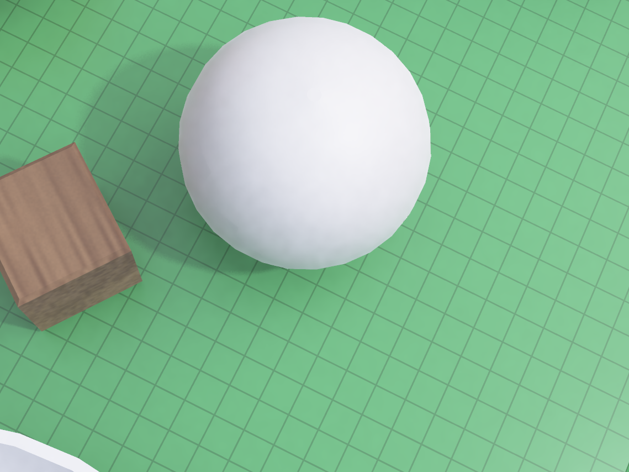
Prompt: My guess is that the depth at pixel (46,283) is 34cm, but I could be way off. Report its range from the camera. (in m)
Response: The depth of pixel (46,283) is 0.259 meters.

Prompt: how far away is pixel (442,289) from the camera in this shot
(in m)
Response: The z-distance from the camera to pixel (442,289) is 0.304 meters.

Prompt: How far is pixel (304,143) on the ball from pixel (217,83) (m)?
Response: Going straight from pixel (304,143) on the ball to pixel (217,83) covers 0.029 meters.

